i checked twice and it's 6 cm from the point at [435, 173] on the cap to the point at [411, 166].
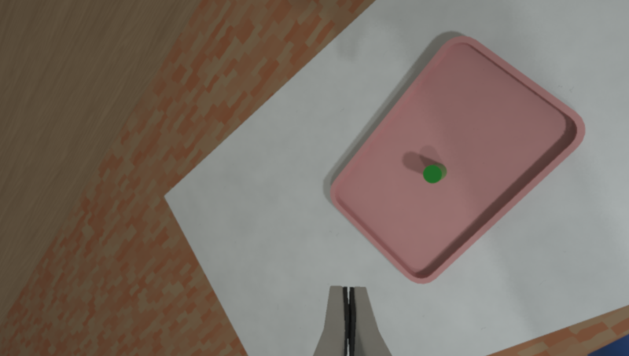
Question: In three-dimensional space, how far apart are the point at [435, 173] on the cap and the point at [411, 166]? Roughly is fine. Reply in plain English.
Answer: No need to estimate: it's 6 cm.

